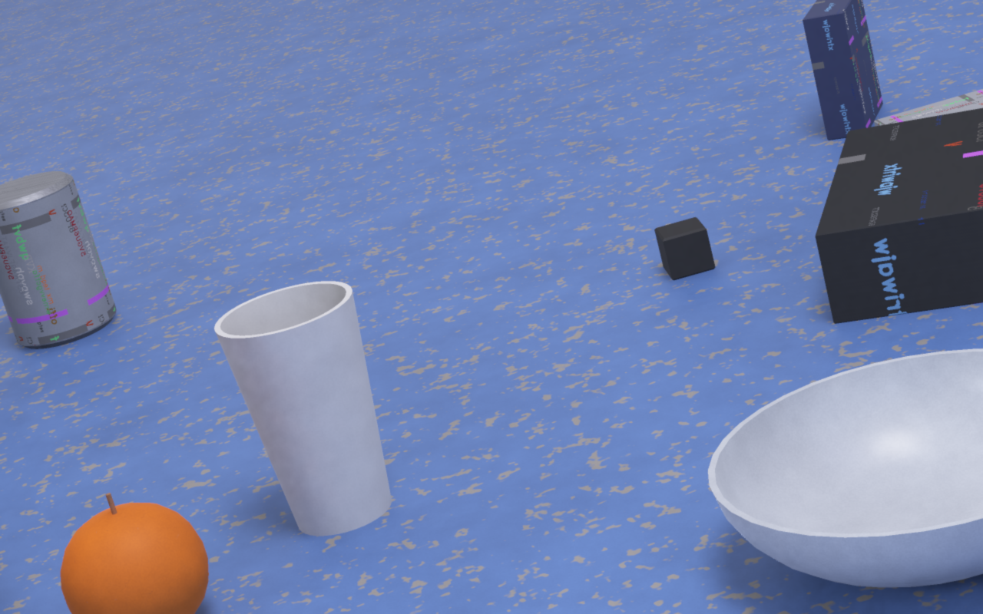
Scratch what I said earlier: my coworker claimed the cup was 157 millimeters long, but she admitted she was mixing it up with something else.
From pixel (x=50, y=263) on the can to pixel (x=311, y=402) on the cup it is 498 millimeters.
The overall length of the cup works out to 127 millimeters.
